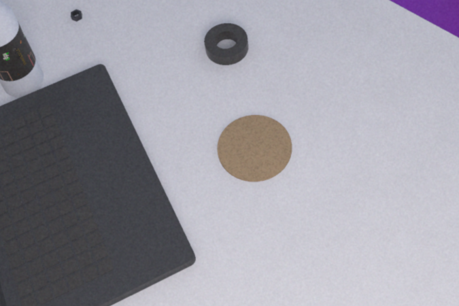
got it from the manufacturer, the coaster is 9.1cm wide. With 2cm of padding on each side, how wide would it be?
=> 13.1cm
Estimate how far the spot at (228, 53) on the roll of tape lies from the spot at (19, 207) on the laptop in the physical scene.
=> 32.6cm
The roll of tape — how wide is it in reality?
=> 5.8cm
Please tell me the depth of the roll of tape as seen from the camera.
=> 94.7cm
